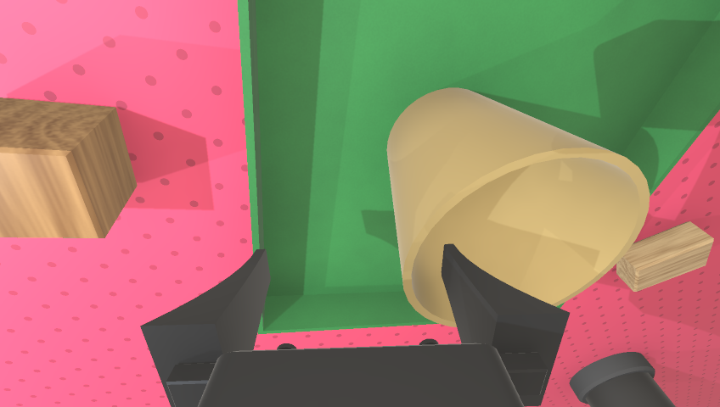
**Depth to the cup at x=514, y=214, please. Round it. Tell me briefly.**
Roughly 16 centimetres from the viewpoint.

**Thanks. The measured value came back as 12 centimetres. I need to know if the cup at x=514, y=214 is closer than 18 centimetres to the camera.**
yes

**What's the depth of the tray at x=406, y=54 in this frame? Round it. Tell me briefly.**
The depth is 11 centimetres.

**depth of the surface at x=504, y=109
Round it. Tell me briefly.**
That's 9 centimetres.

